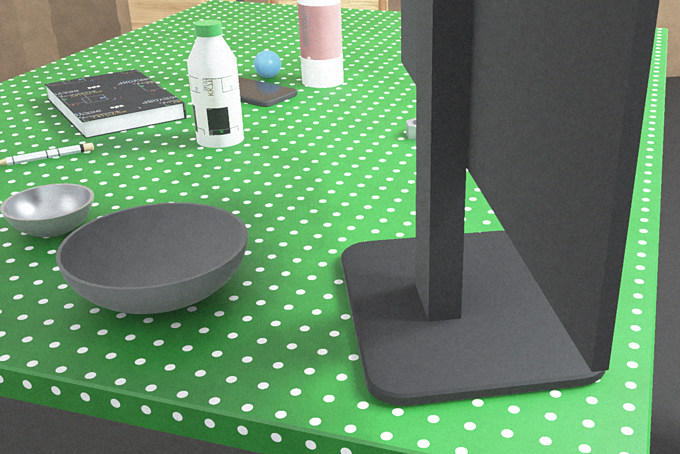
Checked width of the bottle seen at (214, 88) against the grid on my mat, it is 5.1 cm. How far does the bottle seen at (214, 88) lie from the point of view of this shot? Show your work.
True span ≈ 5.1 cm (given)
Endpoints: (190, 86), (238, 81)
Span in the image = √((238 − 190)² + (86 − 81)²) = 48 px
Focal length ≈ 810 px
Depth = focal length × true span ÷ span in the image = 810 × 5.1 ÷ 48 = 86.1 cm
